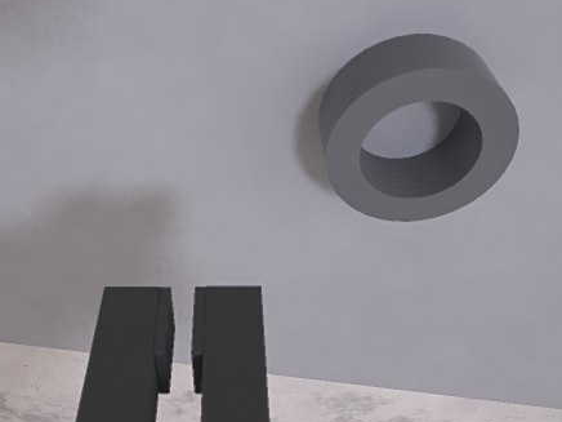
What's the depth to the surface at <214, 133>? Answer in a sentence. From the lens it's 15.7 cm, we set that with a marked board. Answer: The answer is 15.7 cm.
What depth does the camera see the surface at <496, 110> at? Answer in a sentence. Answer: It's 13.7 cm away.
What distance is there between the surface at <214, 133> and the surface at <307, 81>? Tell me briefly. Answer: Straight line: 2.9 cm.
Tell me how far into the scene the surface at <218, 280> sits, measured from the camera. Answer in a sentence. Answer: It's 19.8 cm away.
